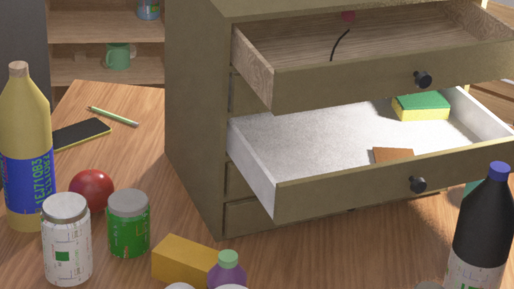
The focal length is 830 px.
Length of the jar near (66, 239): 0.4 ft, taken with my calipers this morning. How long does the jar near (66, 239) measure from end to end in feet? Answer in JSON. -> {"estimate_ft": 0.4}
